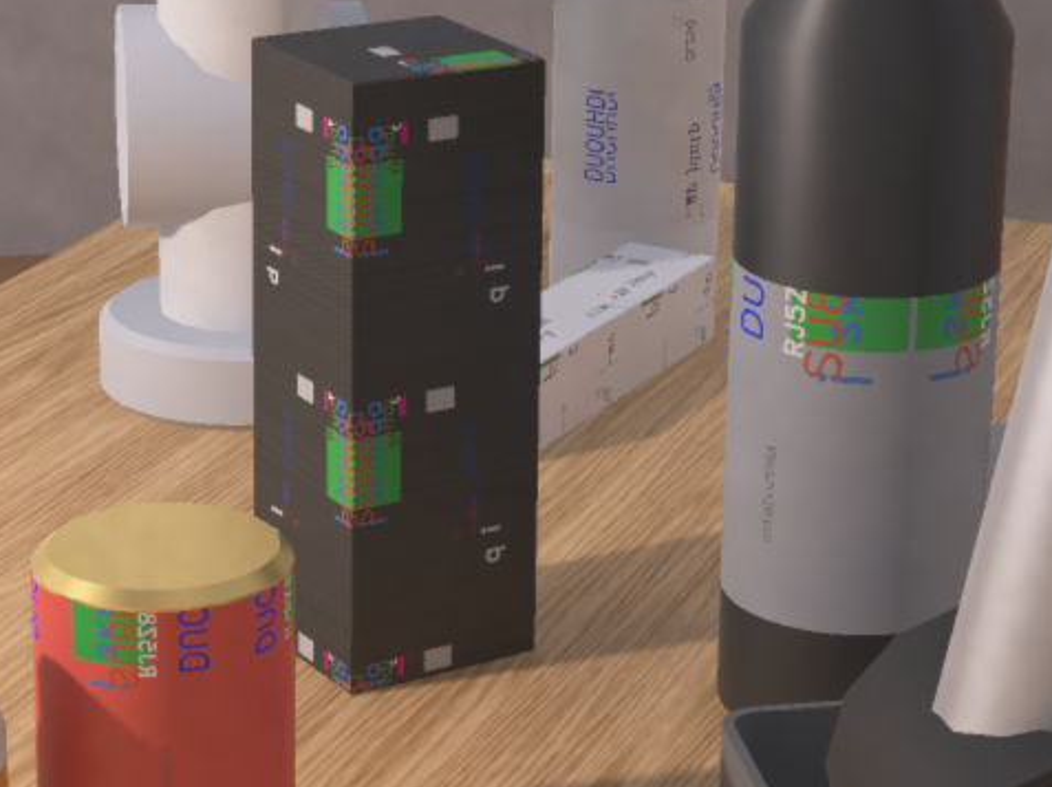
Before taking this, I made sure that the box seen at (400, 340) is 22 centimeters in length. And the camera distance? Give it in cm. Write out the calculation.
True size ≈ 22.0 cm (your figure)
Endpoints: (399, 20), (399, 682)
Apparent size = 682 − 20 = 662 px
Focal length ≈ 3500 px
Depth = focal length × true size ÷ apparent size = 3500 × 22.0 ÷ 662 = 116.3 cm
